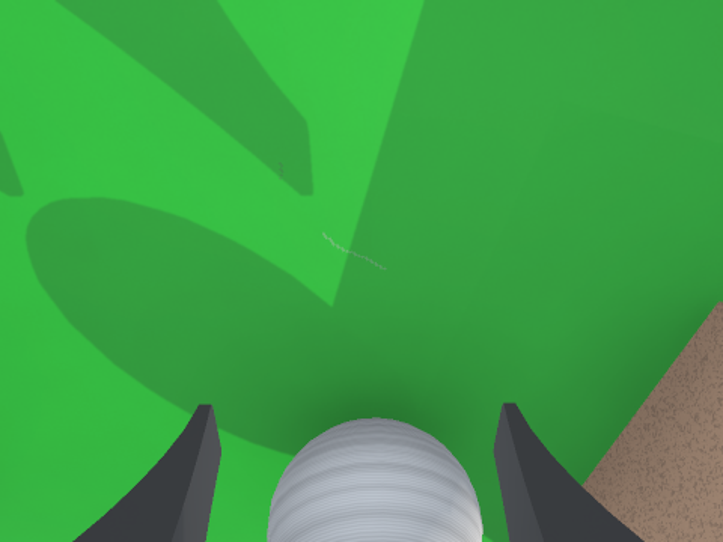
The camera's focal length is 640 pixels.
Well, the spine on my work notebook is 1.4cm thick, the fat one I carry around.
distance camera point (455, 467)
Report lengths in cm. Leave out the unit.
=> 16.4
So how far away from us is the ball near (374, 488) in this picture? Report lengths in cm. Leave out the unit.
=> 14.9
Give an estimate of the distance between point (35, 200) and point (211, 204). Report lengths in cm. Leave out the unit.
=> 3.9
